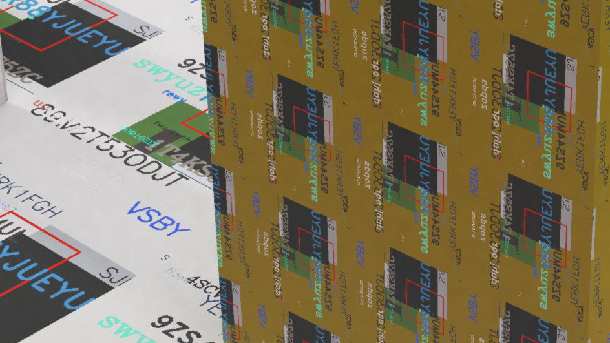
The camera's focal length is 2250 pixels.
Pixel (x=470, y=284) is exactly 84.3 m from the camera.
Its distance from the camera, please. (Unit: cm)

It looks closer to 84.3 cm, so I'd double-check that 84.3 m.

